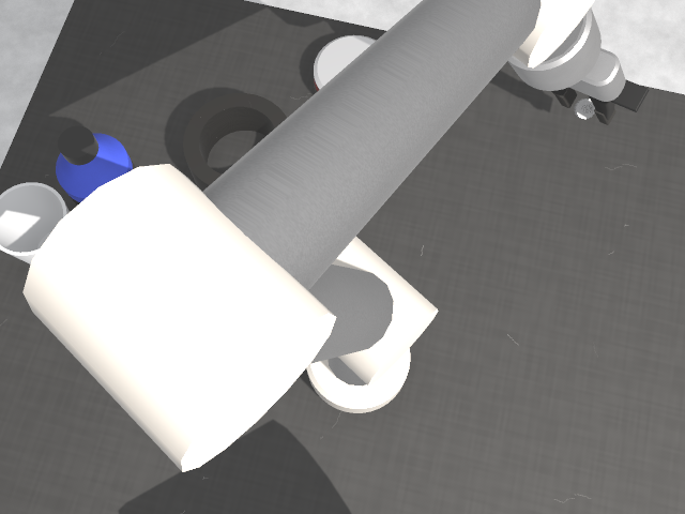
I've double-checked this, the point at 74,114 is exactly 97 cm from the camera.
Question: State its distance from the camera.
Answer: The camera is 97 cm from the point at 74,114.

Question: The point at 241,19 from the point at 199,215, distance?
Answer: 77.6 cm

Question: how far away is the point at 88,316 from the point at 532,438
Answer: I get 65.4 cm.

